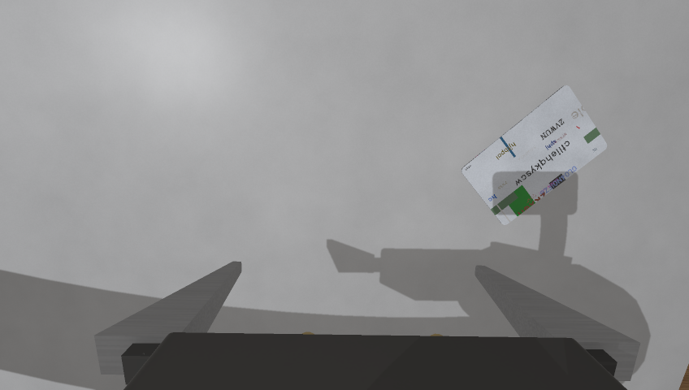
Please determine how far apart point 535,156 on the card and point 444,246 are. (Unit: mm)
About 86 mm.
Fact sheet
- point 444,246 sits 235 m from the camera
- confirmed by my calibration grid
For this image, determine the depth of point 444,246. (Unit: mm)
235 m can't be right. It looks like about 235 mm.
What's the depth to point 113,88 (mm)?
About 204 mm.
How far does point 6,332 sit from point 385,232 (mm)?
About 291 mm.
